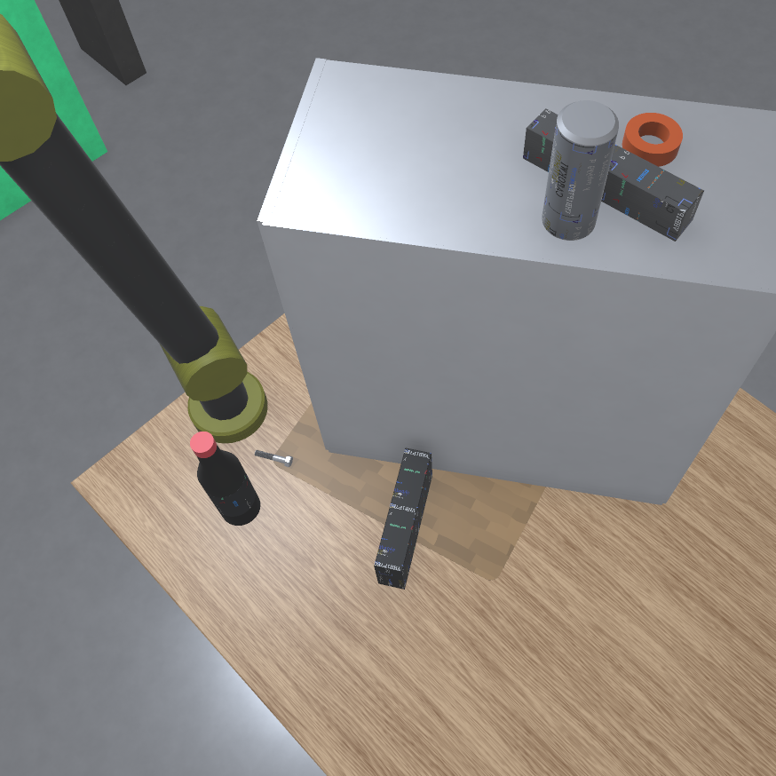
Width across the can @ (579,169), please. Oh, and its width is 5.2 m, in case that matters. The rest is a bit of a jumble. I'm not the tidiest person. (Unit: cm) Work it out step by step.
5.2 m can't be right, so I'll go by the picture.
Distance: about 73.8 cm
Edges: (549, 164), (606, 176)
Span in the image = sqrt((606 - 549)^2 + (176 - 164)^2) = 58 px
Focal length: about 830 px
Physical span = distance * span in the image / focal length = 73.8 * 58 / 830 = 5.2 cm
